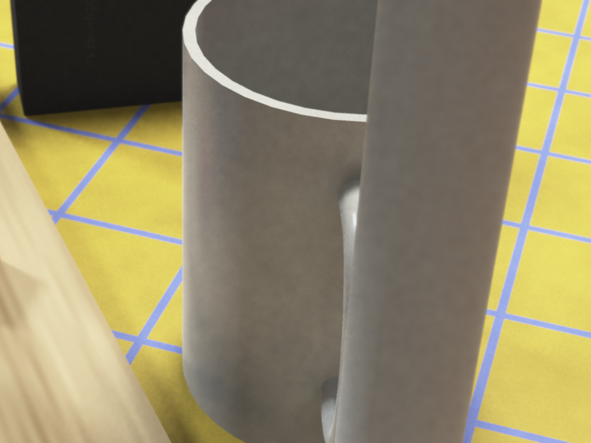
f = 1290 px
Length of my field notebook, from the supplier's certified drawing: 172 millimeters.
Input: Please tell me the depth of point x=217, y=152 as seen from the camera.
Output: 303 millimeters
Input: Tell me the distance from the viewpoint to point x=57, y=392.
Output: 340 millimeters
